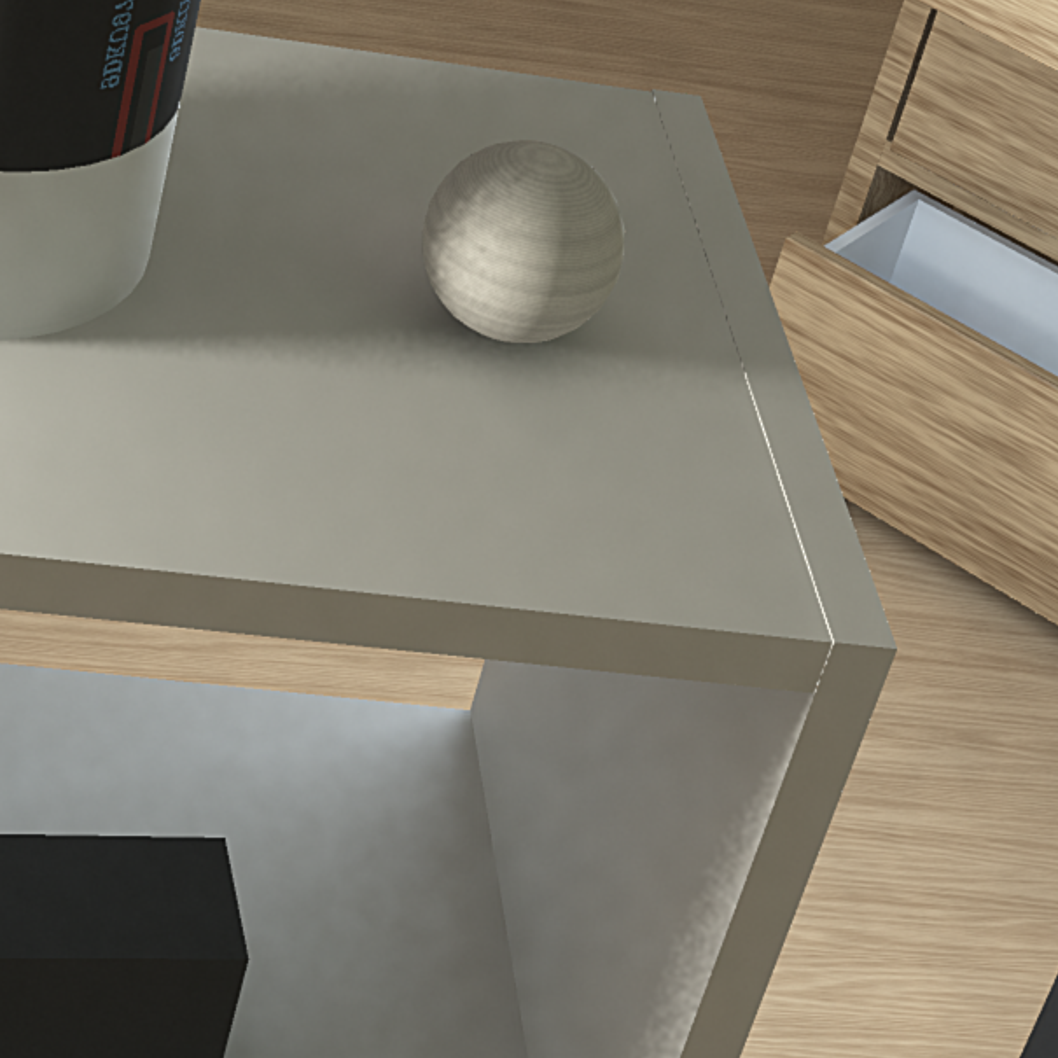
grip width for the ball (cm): 4
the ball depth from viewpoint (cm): 60
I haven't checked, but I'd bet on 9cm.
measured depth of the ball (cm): 60
